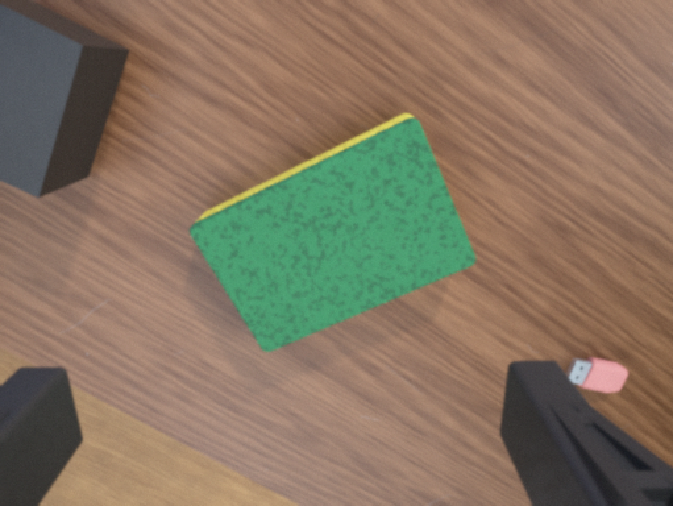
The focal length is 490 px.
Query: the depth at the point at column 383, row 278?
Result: 23 cm
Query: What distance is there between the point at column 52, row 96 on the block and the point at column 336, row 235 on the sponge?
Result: 12.7 cm
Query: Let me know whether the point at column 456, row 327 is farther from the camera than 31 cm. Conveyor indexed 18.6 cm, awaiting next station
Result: no
